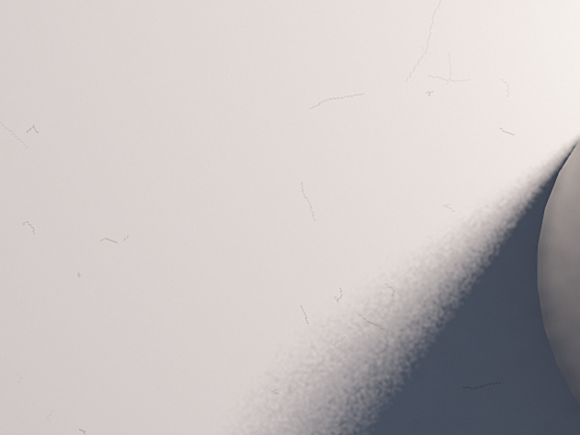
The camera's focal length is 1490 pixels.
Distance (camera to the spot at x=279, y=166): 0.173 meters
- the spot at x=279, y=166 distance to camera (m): 0.173
